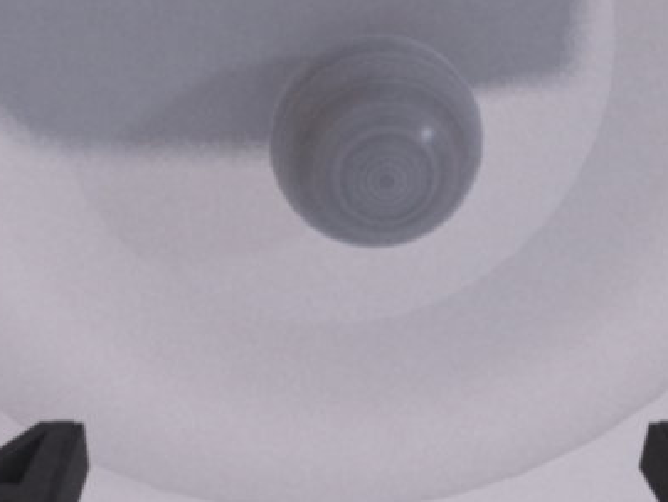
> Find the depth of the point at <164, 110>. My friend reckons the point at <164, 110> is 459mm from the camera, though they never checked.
178mm
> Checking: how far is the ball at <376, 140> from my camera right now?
141mm
